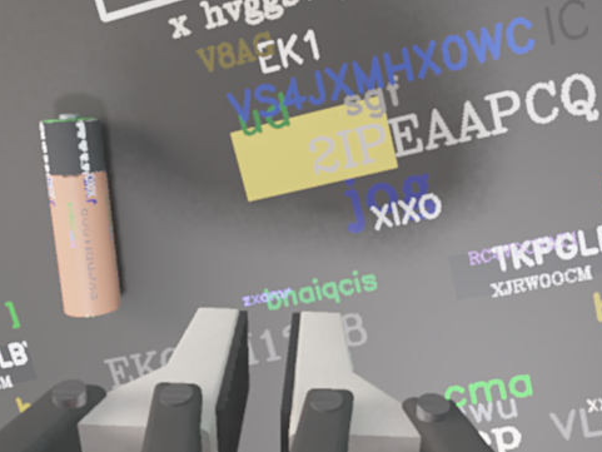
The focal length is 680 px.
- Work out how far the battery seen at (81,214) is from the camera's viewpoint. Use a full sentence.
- The depth at the battery seen at (81,214) is 17.1cm.
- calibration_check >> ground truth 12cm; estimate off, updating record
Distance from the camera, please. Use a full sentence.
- The z-distance from the camera to the battery seen at (81,214) is 12cm.
